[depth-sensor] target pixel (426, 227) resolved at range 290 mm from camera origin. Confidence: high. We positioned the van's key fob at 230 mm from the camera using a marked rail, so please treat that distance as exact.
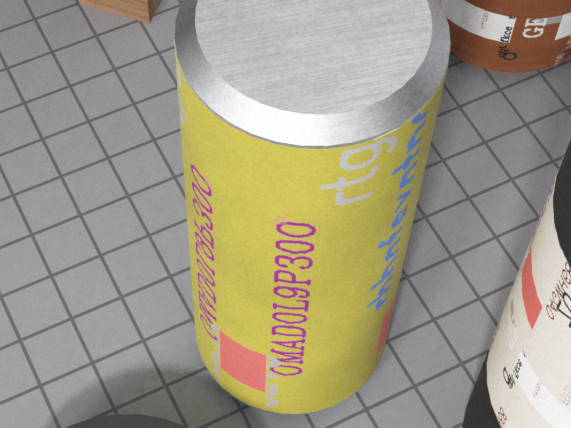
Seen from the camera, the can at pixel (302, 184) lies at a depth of 186 mm.
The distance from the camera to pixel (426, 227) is 290 mm.
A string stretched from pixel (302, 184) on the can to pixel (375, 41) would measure 24 mm.
